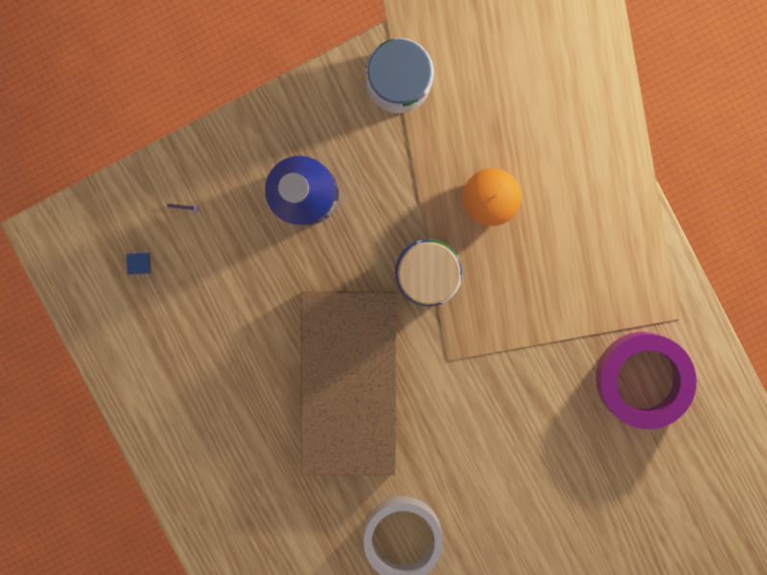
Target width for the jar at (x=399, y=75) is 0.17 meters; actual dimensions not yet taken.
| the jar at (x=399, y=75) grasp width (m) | 0.08 |
